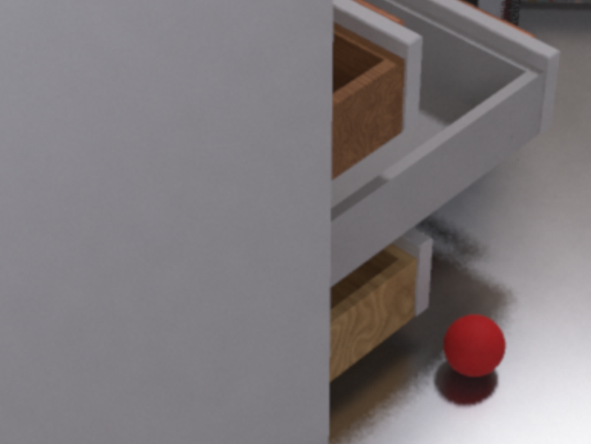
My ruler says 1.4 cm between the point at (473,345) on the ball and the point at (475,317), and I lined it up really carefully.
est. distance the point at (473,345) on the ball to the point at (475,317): 1.4 cm
